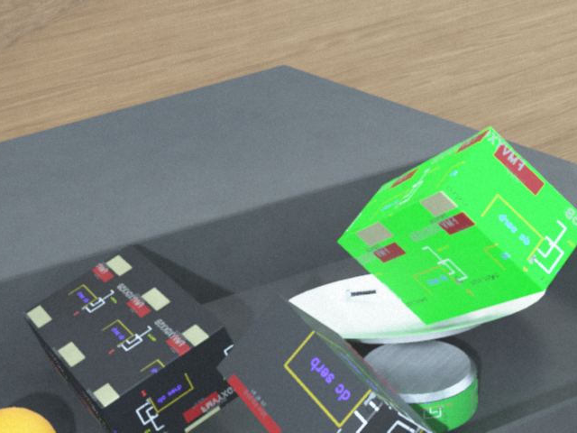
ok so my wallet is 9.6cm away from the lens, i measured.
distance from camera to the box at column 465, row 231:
80cm.
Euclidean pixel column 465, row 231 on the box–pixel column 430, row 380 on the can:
13cm.
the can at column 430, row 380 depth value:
87cm.
